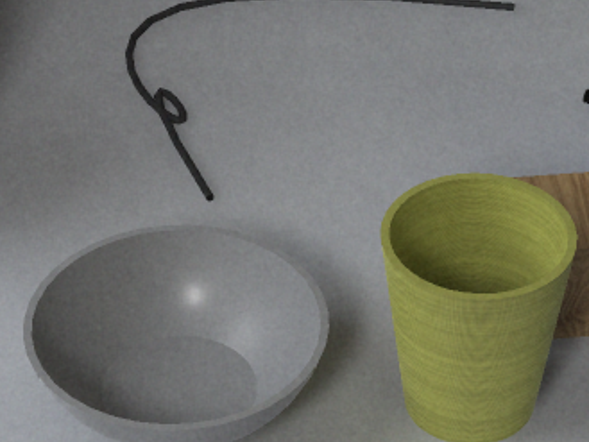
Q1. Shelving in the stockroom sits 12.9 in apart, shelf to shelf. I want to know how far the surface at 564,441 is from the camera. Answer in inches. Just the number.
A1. 35.6

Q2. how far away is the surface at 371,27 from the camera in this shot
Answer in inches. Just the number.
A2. 43.2

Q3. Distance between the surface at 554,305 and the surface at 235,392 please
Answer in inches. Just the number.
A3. 4.9

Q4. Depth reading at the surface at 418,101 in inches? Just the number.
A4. 41.6

